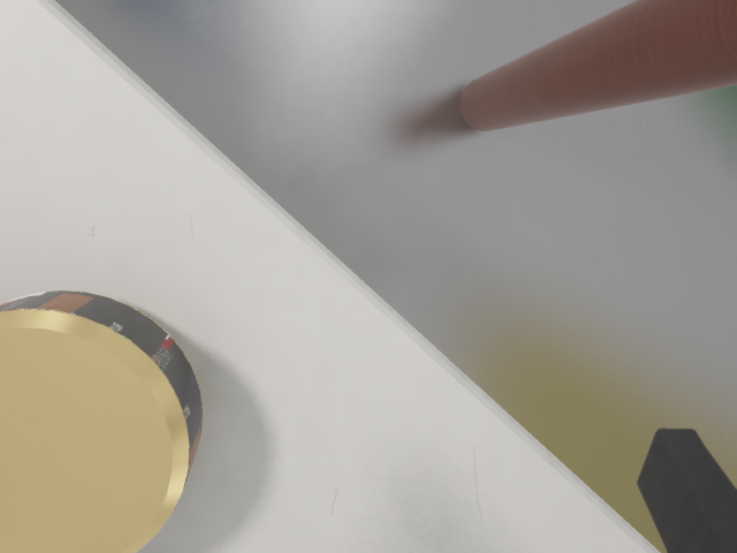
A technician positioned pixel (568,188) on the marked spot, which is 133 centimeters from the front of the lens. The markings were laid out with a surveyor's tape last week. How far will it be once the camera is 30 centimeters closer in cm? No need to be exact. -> 103 centimeters.
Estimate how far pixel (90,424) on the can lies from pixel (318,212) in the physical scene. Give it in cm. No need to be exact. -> 108 centimeters.
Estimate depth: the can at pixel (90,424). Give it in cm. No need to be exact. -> 21 centimeters.
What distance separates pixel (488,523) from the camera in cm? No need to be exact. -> 29 centimeters.
